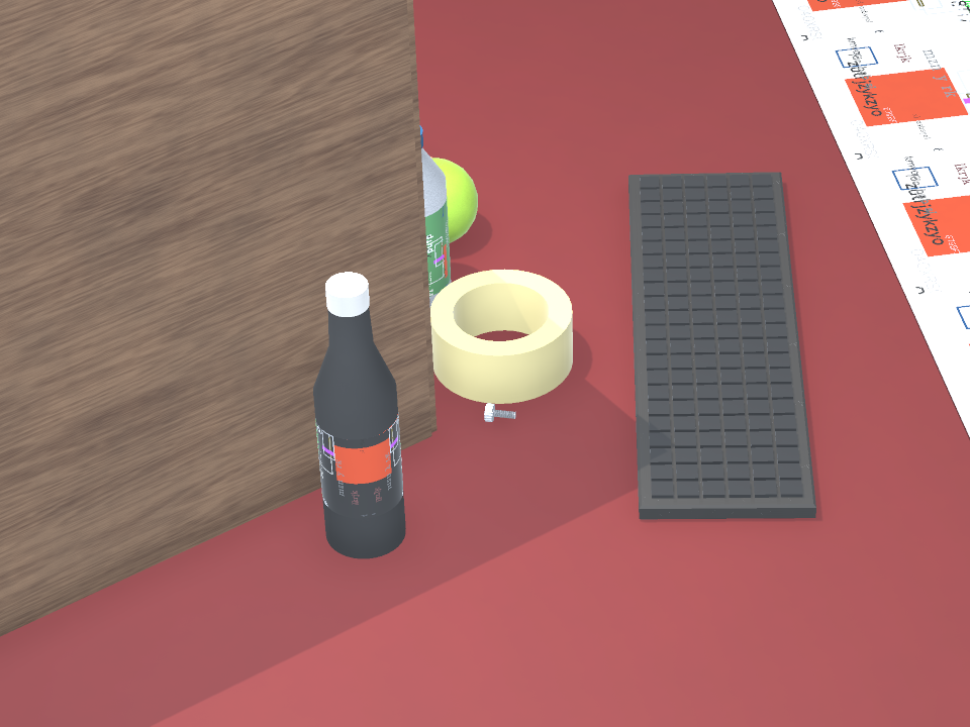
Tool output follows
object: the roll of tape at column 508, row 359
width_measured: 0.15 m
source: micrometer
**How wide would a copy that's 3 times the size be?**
0.45 m

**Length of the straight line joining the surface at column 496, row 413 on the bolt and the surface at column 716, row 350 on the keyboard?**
0.25 m

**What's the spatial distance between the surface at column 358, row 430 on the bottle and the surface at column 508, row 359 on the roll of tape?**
0.3 m

